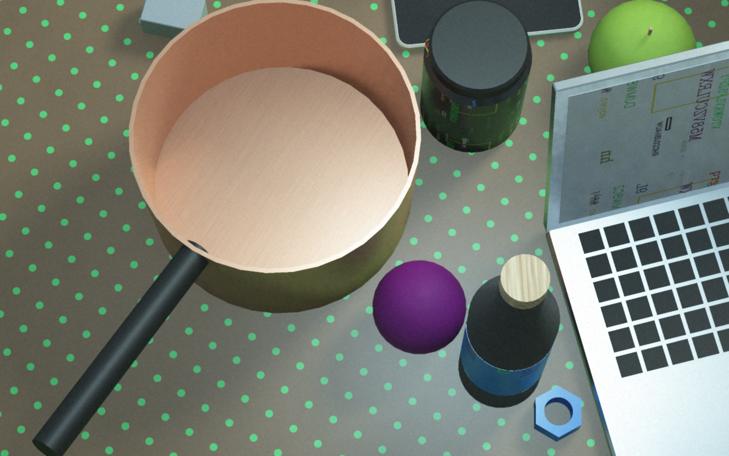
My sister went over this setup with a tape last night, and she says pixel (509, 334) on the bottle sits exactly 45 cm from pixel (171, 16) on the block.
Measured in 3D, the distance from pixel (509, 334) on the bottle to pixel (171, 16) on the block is 45 cm.
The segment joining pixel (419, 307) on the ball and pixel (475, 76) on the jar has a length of 19 cm.
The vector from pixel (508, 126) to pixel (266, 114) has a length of 21 cm.
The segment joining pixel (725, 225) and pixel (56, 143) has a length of 57 cm.
